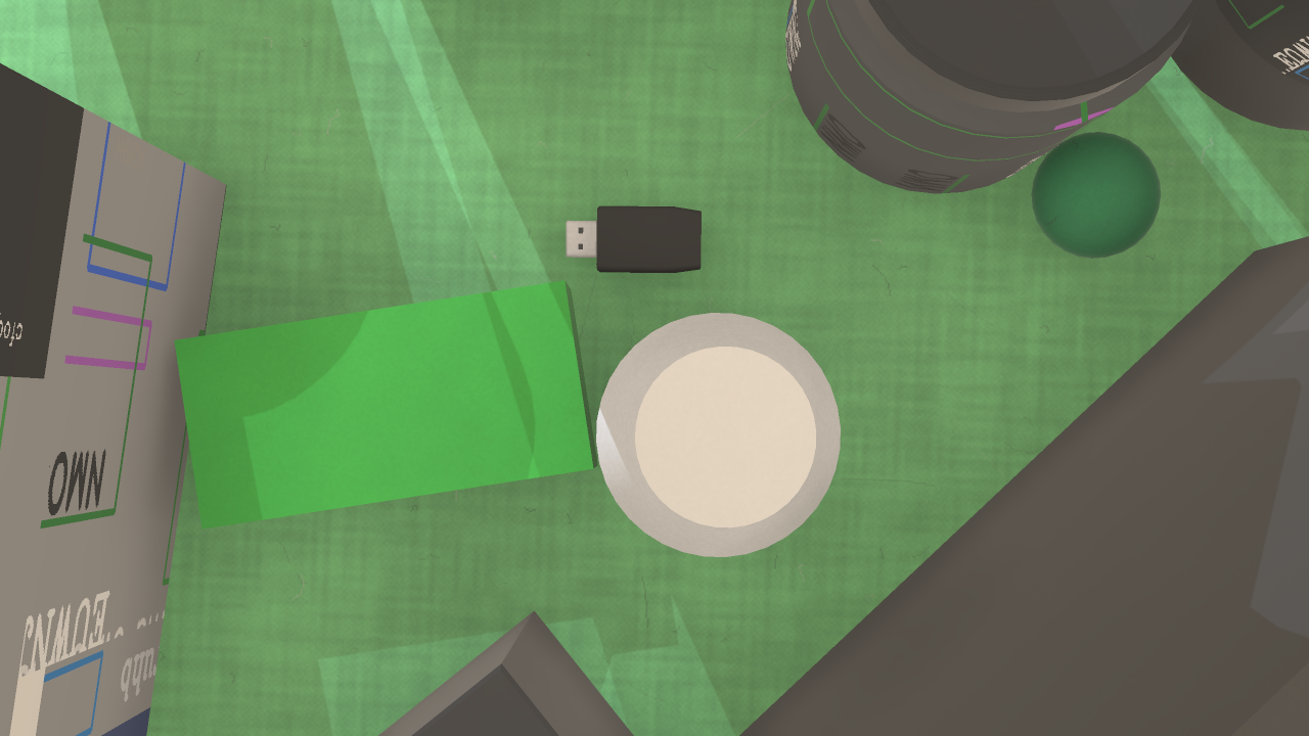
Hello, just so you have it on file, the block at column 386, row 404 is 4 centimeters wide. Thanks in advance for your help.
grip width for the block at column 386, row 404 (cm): 4
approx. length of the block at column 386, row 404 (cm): 8
